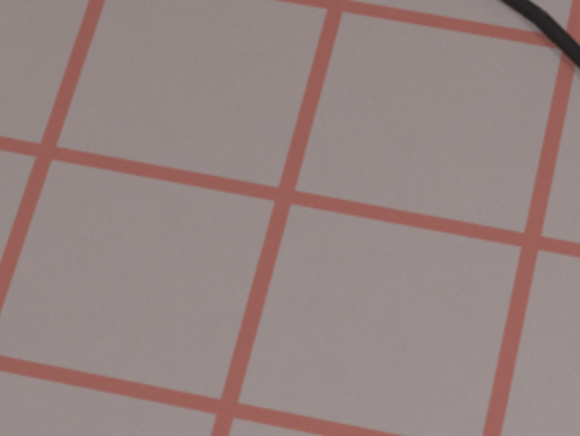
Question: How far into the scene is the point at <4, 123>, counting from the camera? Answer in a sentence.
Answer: That's 51.4 cm.

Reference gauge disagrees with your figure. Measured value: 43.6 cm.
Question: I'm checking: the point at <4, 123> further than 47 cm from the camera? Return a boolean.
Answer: False

